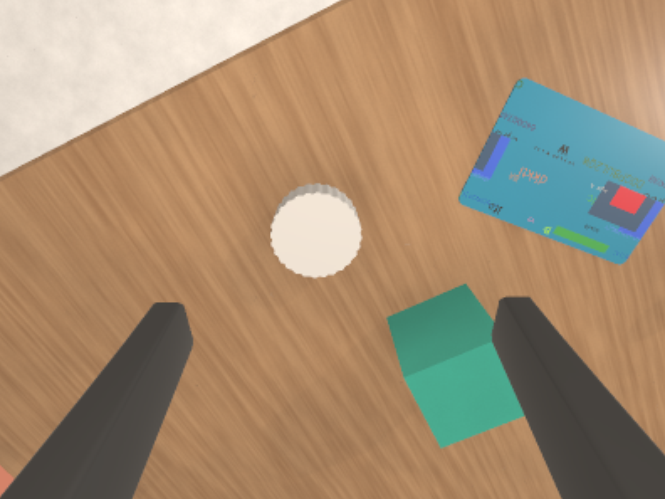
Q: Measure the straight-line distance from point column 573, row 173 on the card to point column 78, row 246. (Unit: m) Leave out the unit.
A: 0.21
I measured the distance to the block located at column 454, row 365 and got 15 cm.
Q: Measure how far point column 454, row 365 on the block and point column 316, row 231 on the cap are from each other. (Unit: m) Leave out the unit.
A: 0.073
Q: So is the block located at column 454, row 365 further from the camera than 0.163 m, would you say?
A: No
